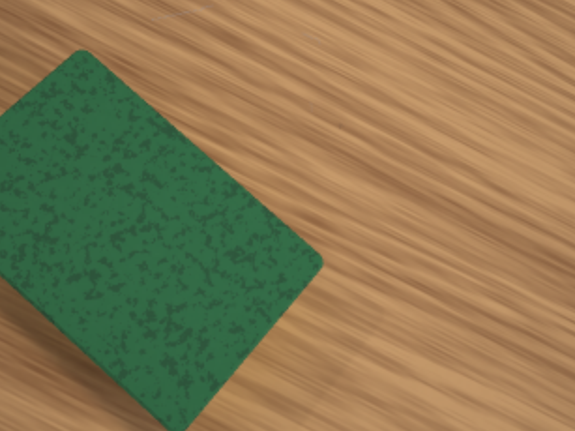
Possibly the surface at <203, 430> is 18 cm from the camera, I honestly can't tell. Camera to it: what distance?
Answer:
around 18.5 cm
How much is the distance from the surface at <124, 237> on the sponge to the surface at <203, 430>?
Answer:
around 6.6 cm
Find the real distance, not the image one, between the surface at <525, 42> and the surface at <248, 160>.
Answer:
around 12.3 cm
